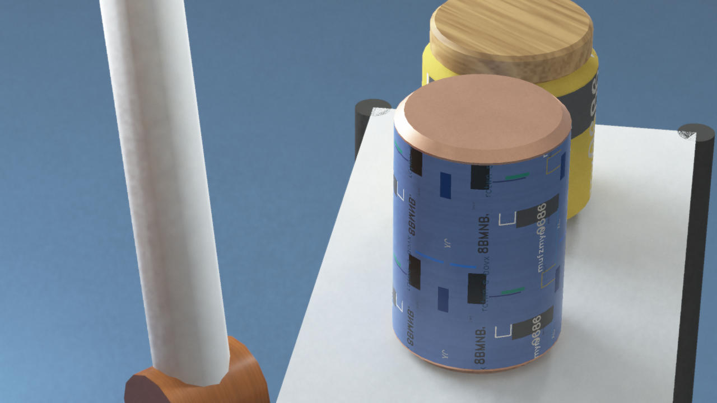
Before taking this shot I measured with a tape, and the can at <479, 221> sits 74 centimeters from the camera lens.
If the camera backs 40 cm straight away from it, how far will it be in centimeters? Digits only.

114

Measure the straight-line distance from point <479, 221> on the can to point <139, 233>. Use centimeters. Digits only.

35.1

